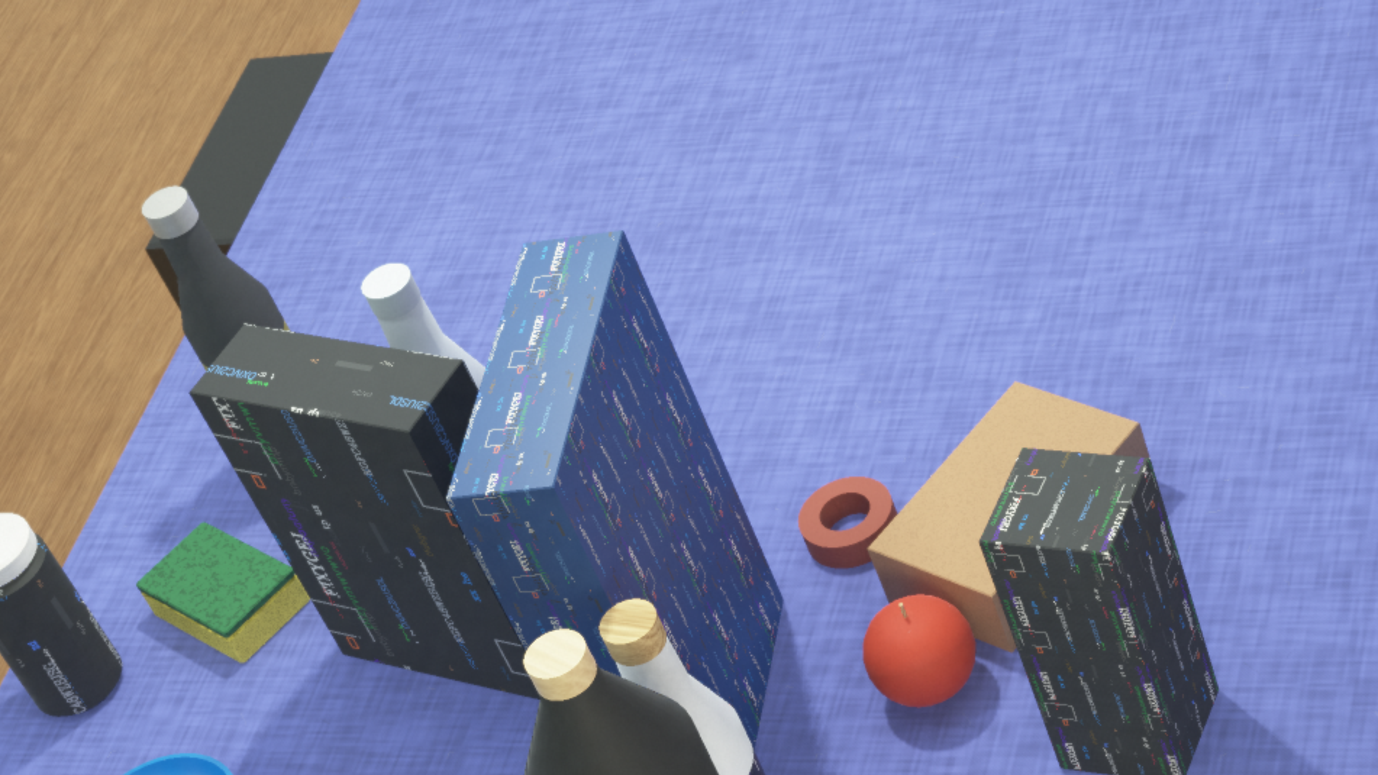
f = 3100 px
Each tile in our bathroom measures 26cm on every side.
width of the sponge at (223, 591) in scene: 7cm
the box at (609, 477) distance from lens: 161cm
